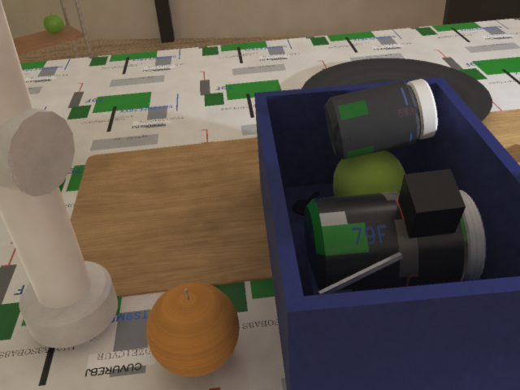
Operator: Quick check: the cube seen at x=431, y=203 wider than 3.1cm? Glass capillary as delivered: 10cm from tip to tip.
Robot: Yes
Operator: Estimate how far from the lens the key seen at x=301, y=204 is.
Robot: 57.8cm
